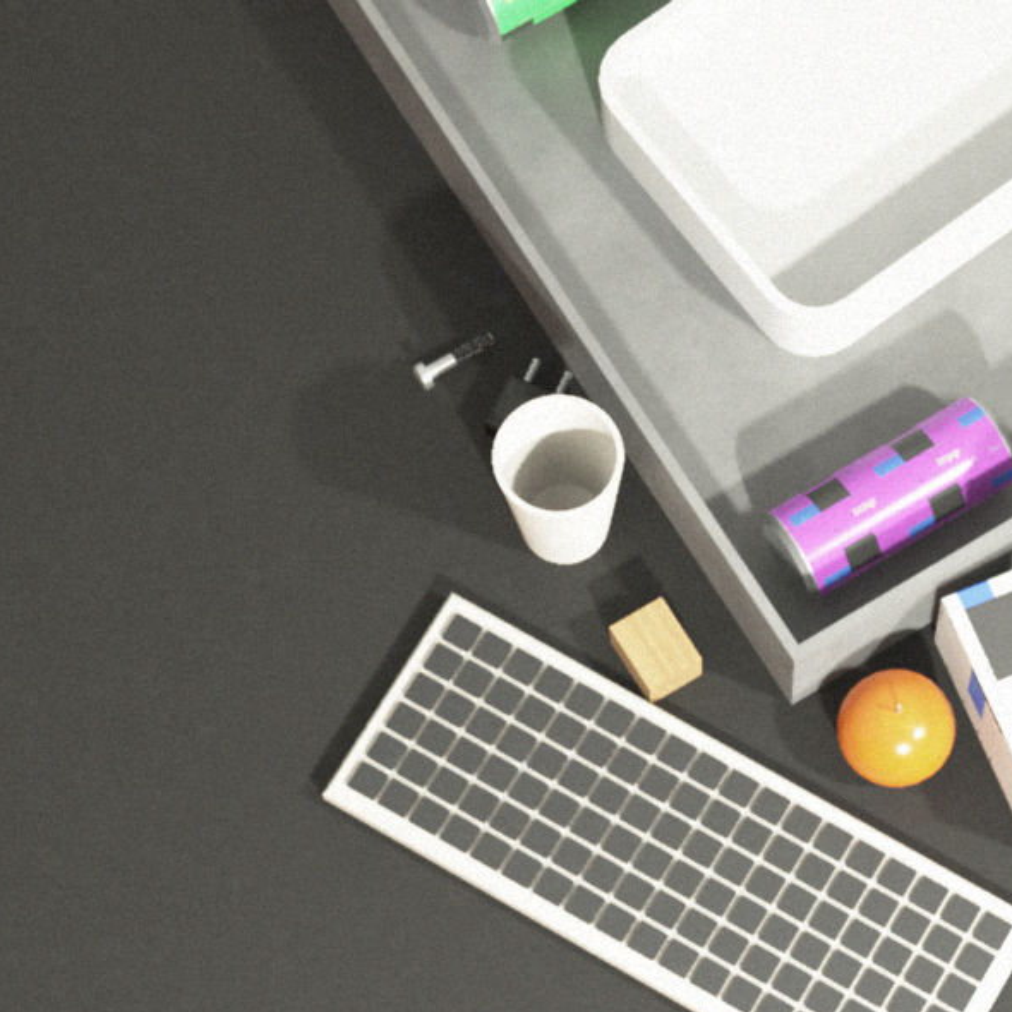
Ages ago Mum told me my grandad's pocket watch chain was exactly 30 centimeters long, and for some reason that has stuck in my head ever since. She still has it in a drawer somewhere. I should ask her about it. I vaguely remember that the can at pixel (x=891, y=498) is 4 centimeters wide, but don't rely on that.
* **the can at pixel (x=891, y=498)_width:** 5 centimeters
